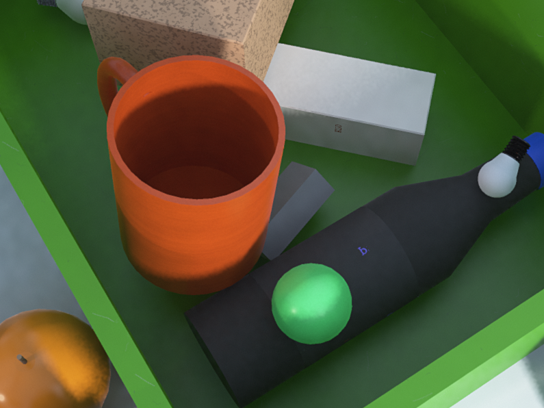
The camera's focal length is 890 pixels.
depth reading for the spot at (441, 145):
56.2 cm
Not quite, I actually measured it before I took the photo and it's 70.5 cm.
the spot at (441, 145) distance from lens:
70.5 cm
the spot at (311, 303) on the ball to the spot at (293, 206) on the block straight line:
12.5 cm
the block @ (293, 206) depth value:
63.9 cm
